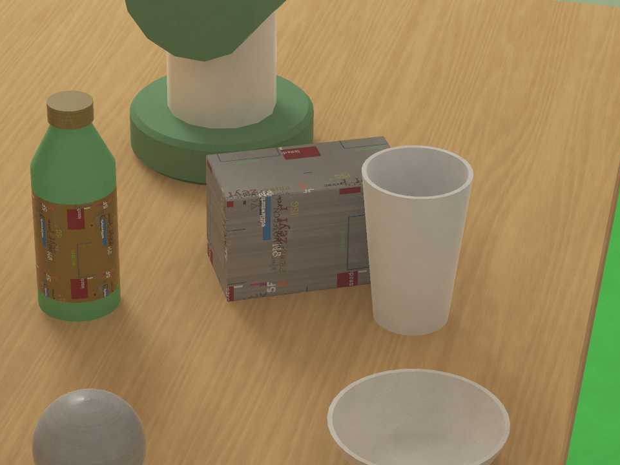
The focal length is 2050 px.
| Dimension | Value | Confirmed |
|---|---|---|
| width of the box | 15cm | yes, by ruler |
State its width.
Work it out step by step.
Physical size = 15.0 cm (your figure)
No estimate is needed, so the answer is 15.0 cm.
